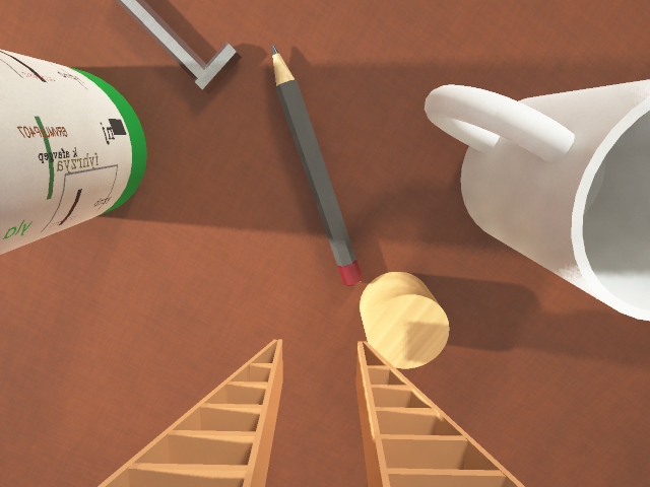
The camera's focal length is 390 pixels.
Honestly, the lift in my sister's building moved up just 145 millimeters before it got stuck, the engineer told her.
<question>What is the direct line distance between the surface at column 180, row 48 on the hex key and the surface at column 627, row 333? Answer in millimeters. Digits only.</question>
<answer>258</answer>
